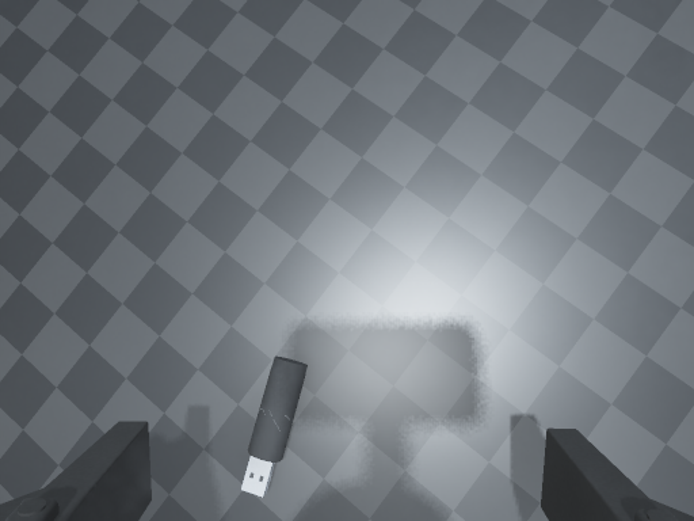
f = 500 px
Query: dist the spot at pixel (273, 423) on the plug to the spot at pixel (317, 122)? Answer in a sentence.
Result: I get 11.3 cm.
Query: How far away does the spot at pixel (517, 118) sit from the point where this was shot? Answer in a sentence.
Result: It's roughly 18.6 cm from the lens.
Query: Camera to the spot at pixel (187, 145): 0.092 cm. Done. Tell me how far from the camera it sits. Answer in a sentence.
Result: Roughly 20.1 cm. The 0.092 cm figure must have the wrong number or unit.
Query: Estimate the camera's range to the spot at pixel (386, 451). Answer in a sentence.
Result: It's 17.4 cm away.
